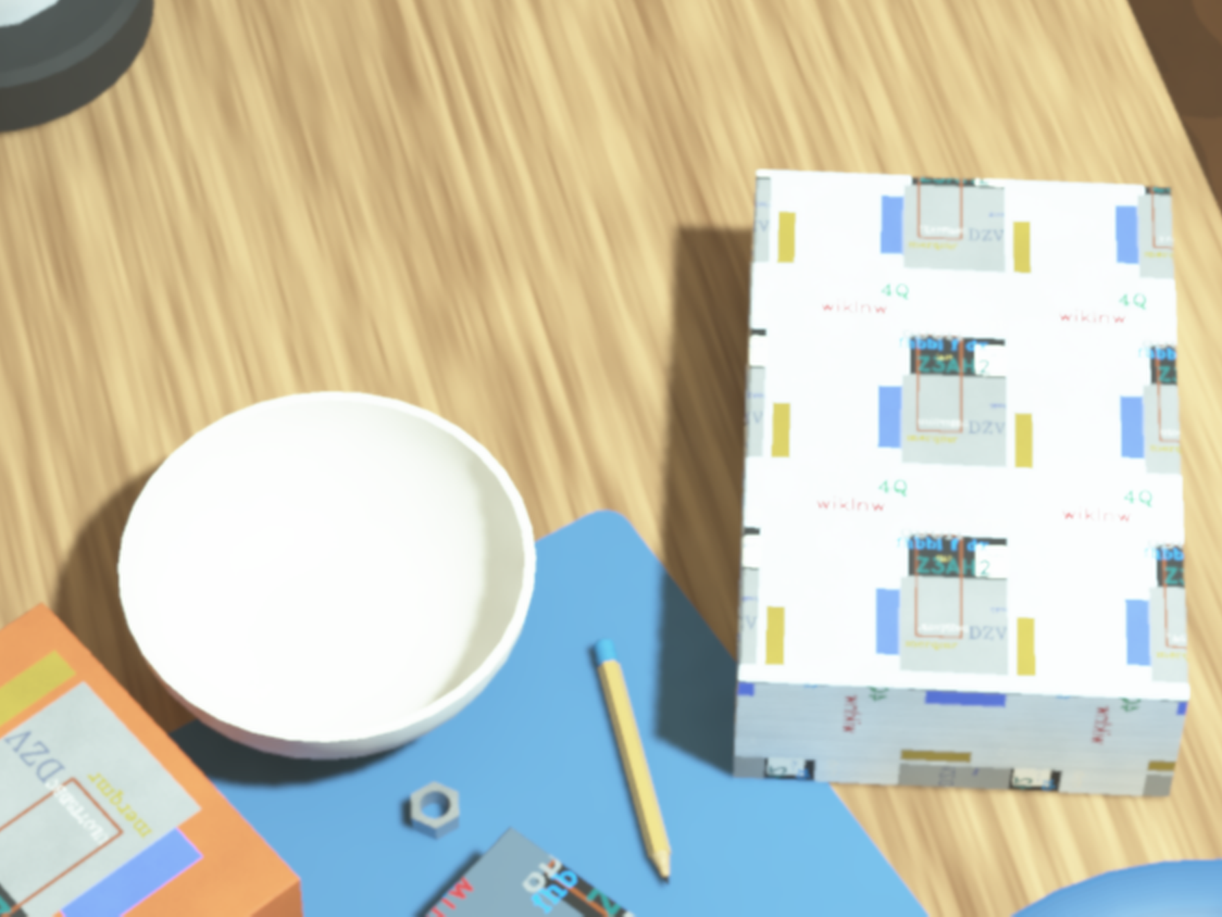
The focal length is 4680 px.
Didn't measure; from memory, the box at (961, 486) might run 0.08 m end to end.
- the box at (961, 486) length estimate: 0.23 m
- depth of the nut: 1.61 m
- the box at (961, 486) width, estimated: 0.15 m
